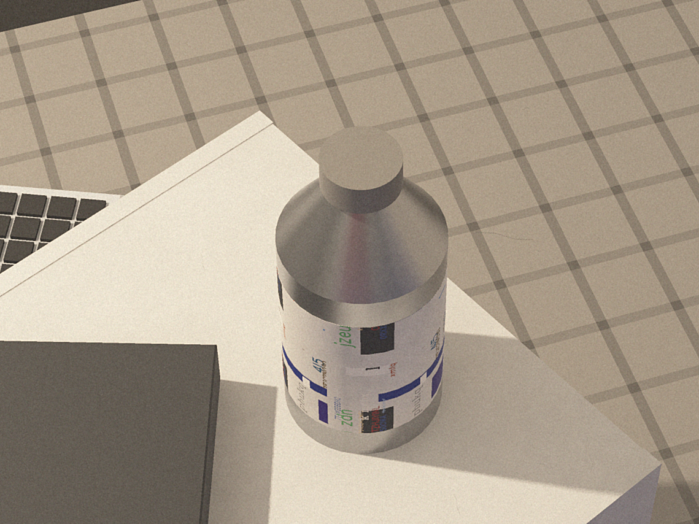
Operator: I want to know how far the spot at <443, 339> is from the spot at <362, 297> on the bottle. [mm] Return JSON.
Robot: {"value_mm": 71}
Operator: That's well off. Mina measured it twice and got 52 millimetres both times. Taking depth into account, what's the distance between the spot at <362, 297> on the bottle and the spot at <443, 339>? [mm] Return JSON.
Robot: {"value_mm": 52}
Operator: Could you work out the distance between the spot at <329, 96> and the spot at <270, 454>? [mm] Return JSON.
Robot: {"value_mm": 432}
